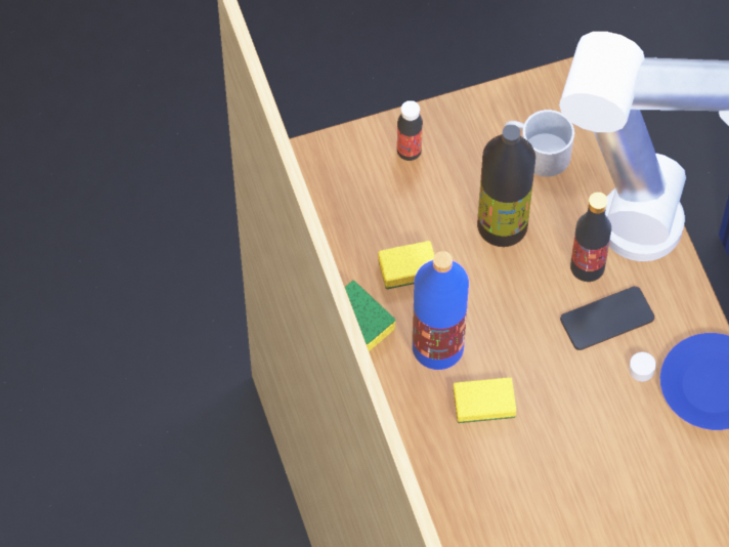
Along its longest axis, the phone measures 0.5 ft.
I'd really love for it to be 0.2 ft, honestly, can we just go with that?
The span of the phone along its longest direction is 0.5 ft.
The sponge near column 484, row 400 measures 0.2 ft across.
